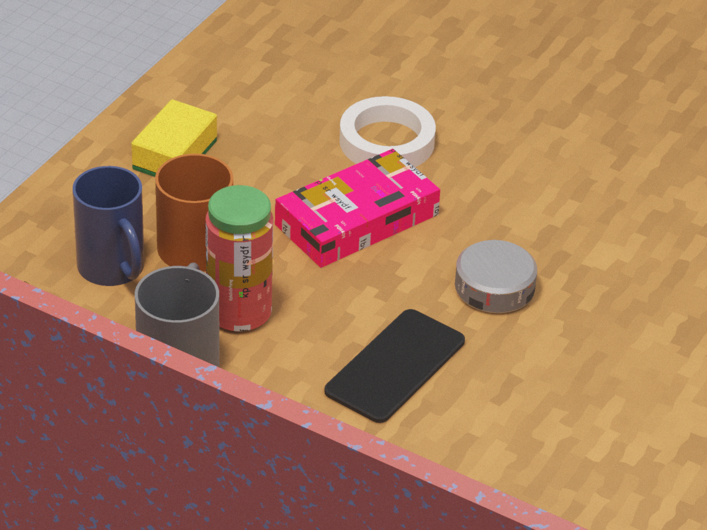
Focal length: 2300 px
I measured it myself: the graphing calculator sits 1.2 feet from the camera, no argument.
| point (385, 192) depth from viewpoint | 8.2 feet |
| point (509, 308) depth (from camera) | 7.9 feet |
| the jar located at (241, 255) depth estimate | 7.5 feet |
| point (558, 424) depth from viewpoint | 7.5 feet |
